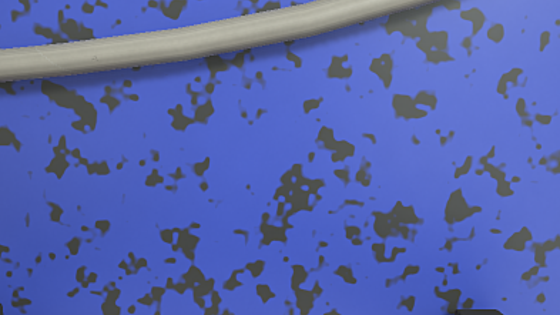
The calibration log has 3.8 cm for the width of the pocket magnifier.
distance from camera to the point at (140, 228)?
12.6 cm.

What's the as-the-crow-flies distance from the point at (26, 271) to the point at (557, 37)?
They're about 12.2 cm apart.

